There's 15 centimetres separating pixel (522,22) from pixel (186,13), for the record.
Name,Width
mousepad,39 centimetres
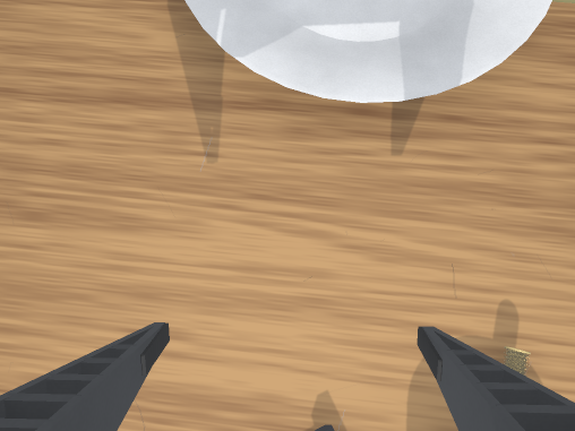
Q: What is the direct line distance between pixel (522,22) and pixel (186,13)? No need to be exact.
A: 15 centimetres
